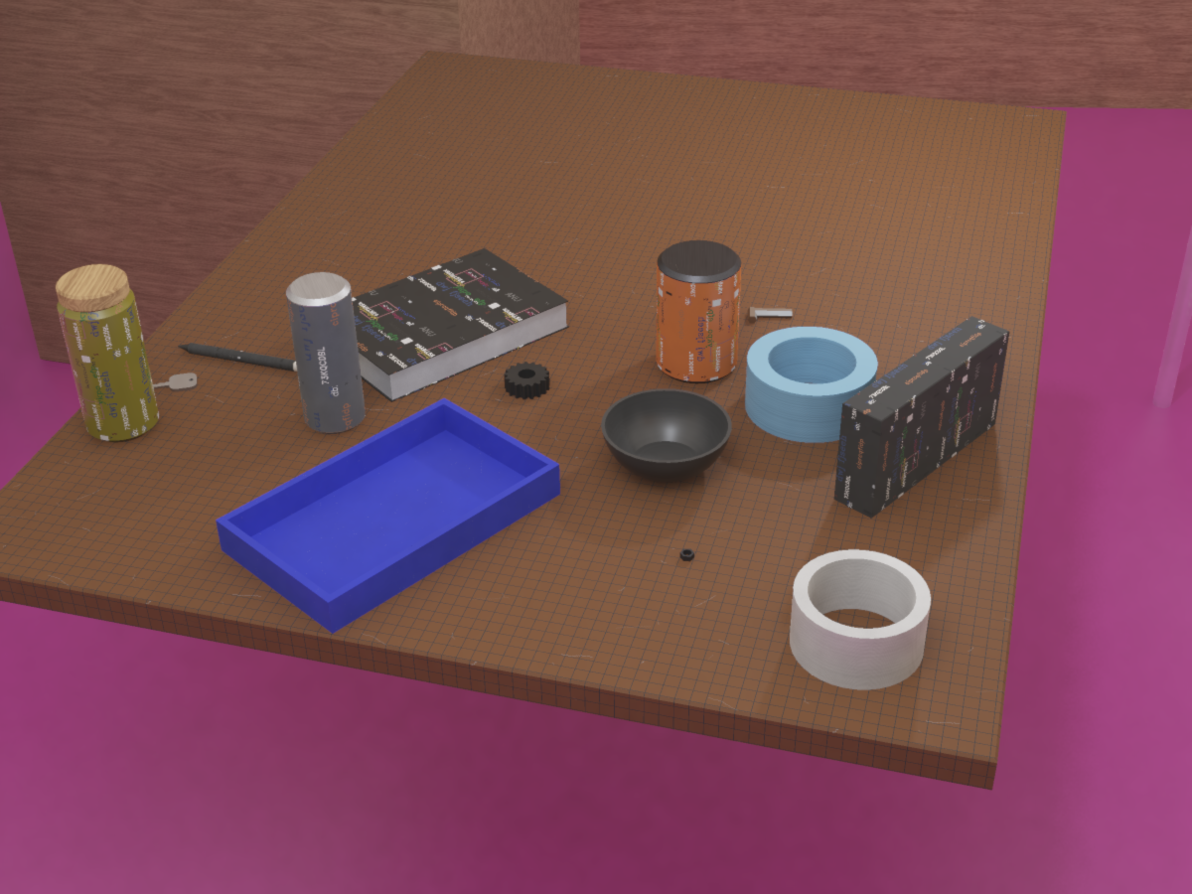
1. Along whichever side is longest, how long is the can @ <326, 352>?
about 0.14 m
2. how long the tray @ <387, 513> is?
about 0.24 m
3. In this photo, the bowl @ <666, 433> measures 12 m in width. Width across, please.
That 12 m doesn't fit this picture. I'd estimate 0.1 m.
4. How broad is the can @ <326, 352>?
about 0.05 m
